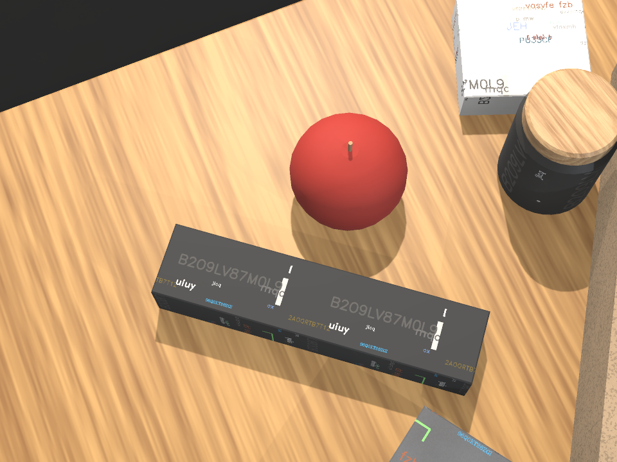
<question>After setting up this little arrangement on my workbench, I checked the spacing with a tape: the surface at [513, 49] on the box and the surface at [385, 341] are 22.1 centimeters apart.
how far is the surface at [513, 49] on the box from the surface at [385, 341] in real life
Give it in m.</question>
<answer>0.221</answer>
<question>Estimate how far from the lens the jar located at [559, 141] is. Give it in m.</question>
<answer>0.623</answer>
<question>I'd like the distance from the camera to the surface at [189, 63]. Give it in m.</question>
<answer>0.749</answer>
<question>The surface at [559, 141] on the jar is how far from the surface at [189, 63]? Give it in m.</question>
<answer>0.268</answer>
